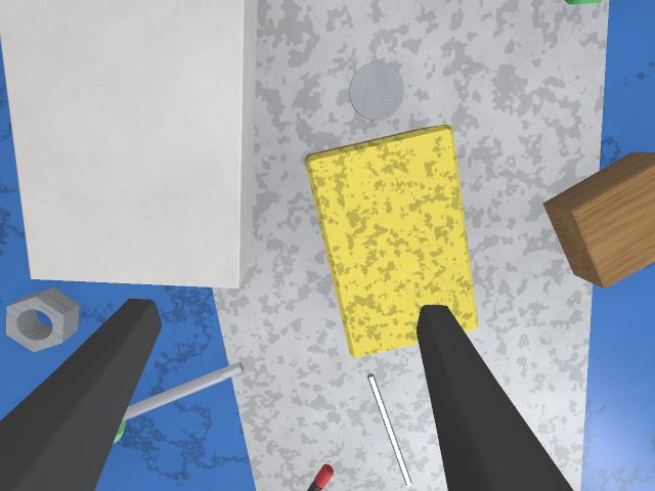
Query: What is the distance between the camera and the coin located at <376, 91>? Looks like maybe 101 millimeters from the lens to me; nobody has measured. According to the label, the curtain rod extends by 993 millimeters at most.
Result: It's roughly 177 millimeters from the lens.
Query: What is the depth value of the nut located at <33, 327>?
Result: Maybe 191 millimeters.
